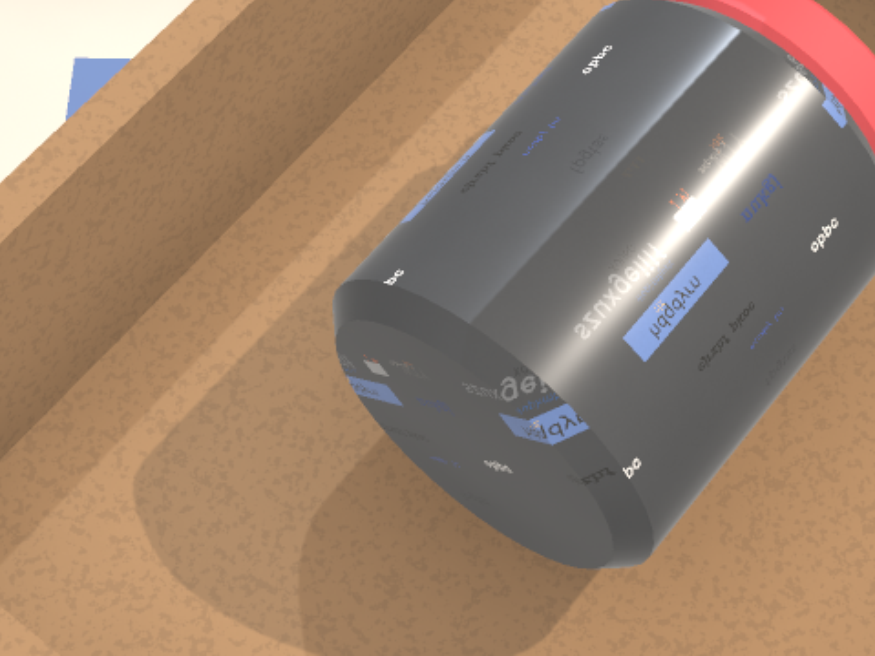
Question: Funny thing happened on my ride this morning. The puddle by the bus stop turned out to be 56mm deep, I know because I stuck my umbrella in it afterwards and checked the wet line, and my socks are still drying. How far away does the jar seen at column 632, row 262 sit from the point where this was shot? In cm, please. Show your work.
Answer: True size ≈ 8.4 cm
Endpoints: (496, 122), (785, 385)
Size in pixels = sqrt((785 - 496)^2 + (385 - 122)^2) = 391 px
Focal length ≈ 2190 px
Depth = focal length * true size / size in pixels = 2190 * 8.4 / 391 = 47.0 cm
